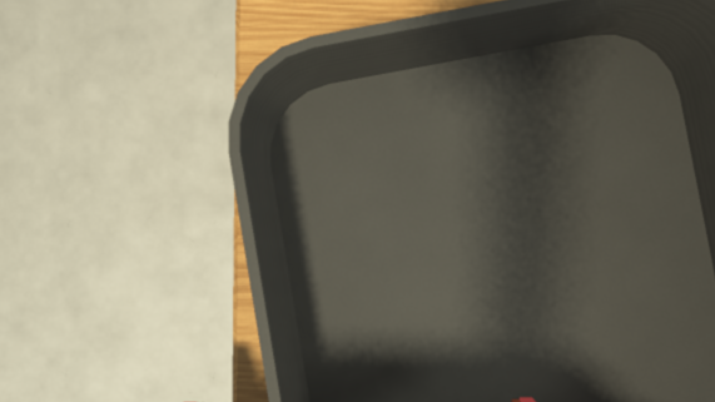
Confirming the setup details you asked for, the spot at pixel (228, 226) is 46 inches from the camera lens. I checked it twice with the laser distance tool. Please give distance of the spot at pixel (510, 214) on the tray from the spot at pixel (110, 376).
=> 46.4 inches
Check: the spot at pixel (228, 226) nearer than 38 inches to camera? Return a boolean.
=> False
